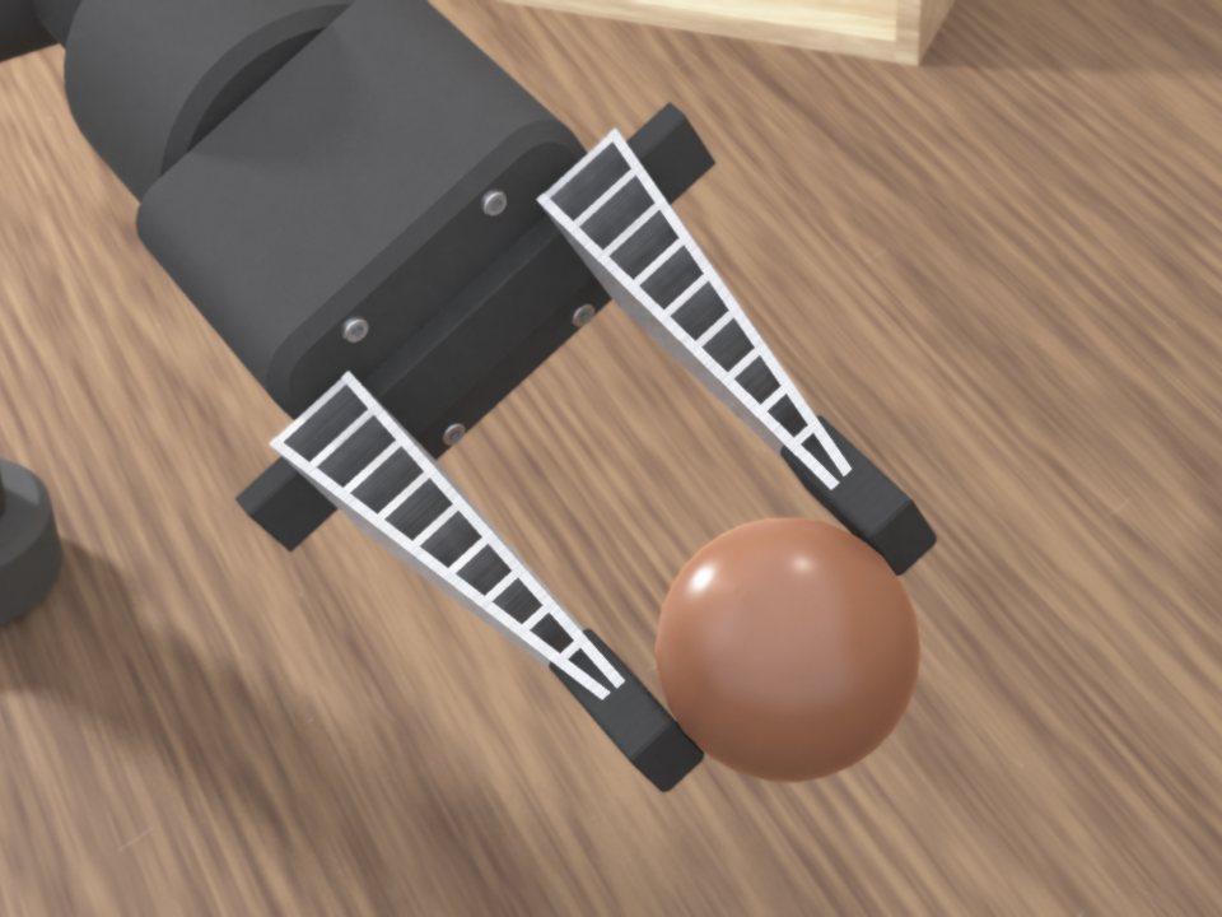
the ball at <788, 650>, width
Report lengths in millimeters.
Roughly 42 mm.
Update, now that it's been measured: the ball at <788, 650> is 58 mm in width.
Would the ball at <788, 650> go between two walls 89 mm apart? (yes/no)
Yes.
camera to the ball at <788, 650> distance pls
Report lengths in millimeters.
Roughly 521 mm.
